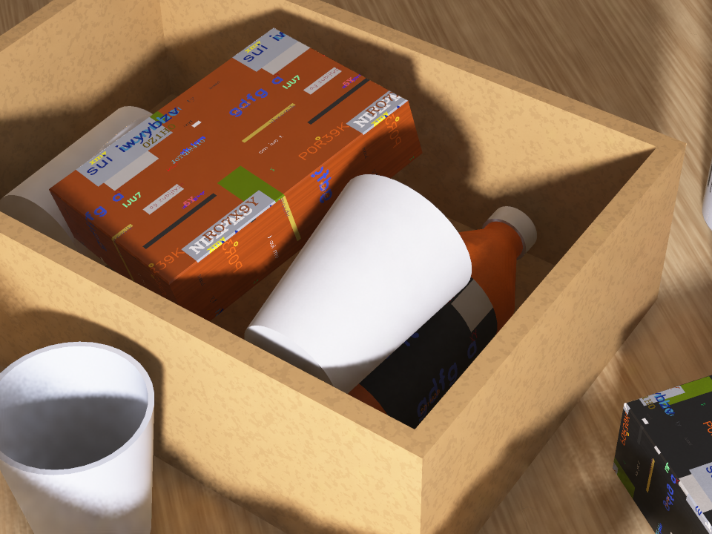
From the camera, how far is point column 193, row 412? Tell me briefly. 28.6 inches, roughly.
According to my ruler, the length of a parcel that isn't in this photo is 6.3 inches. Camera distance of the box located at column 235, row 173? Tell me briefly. Its depth is about 30.3 inches.
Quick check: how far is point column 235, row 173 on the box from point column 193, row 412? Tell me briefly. approx 5.2 inches
